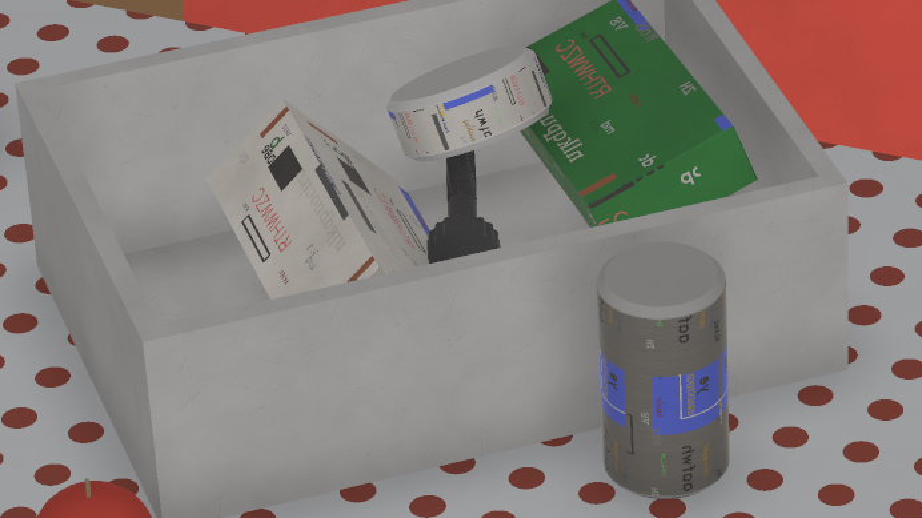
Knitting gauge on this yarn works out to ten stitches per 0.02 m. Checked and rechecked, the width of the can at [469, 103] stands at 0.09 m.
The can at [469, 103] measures 0.09 m across.
